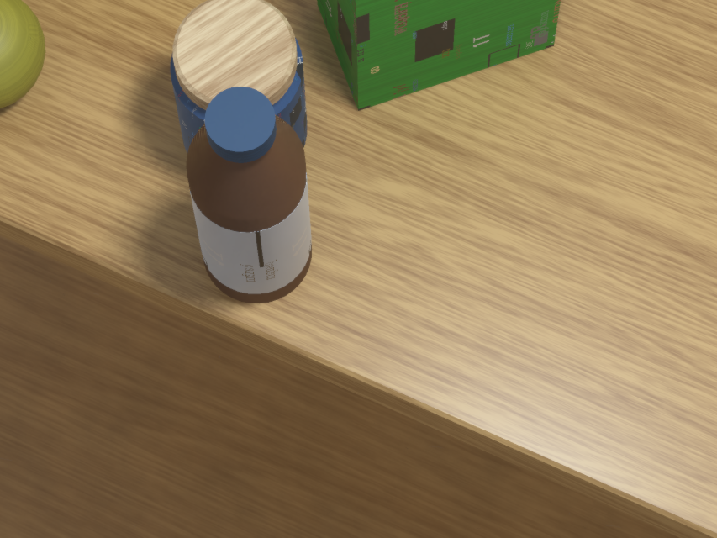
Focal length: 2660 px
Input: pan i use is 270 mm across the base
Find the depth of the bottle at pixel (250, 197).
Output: I'd say 1158 mm.
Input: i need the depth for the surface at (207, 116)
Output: The camera is 1129 mm from the surface at (207, 116).
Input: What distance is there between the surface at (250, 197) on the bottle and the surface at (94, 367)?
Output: Roughly 991 mm.
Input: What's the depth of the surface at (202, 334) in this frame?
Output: Roughly 2137 mm.
